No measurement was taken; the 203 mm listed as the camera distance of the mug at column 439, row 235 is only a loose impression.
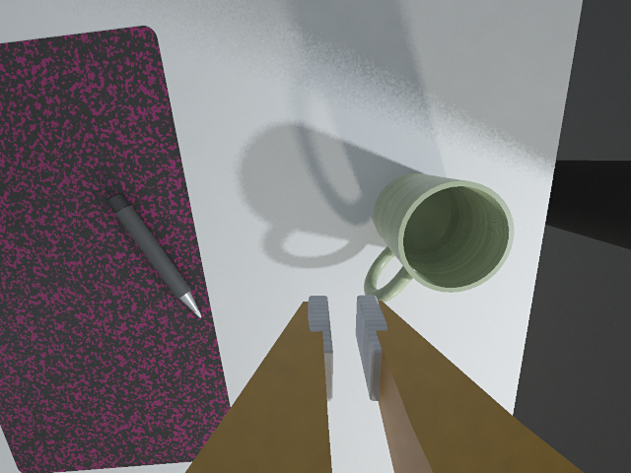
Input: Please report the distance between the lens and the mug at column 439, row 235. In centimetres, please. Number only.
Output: 27.6
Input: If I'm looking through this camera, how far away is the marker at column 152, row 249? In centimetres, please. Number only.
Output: 27.2
